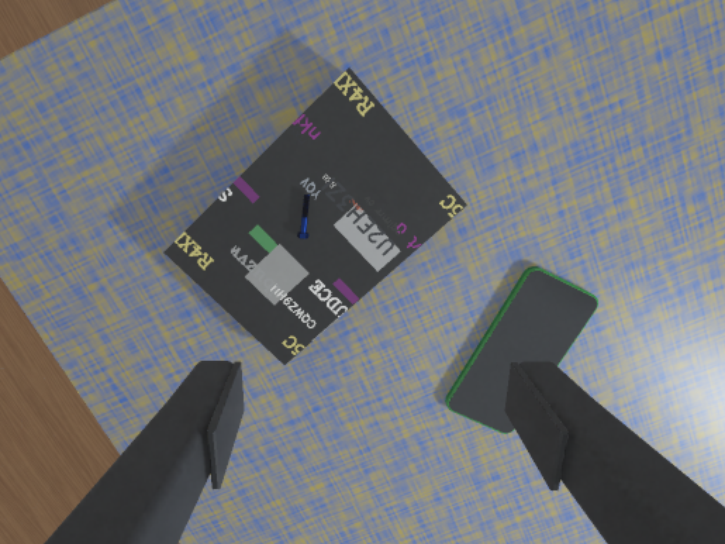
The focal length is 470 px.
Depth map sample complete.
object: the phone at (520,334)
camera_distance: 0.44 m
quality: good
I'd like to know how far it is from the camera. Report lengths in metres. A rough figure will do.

0.44 m

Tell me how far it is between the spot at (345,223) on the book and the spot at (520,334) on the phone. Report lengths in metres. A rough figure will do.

0.19 m

